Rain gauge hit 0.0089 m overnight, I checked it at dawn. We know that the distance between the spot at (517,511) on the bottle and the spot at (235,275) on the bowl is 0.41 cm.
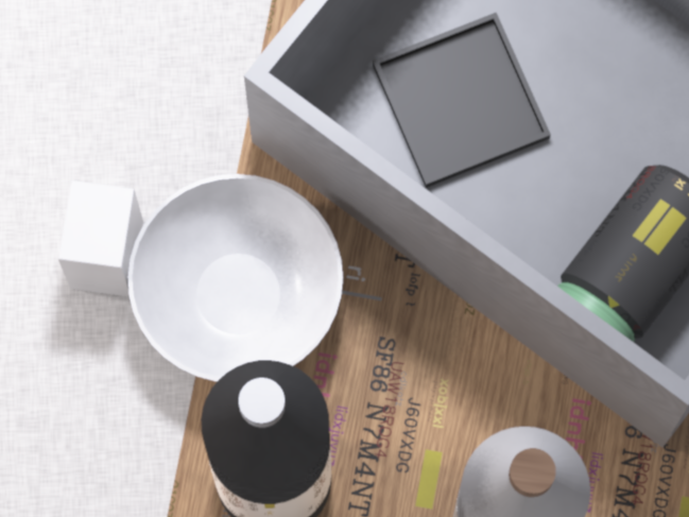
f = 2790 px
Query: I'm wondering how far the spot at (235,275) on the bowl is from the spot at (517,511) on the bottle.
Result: Roughly 0.41 m. The 0.41 cm figure must have the wrong number or unit.
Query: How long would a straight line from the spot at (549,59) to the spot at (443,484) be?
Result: 0.35 m
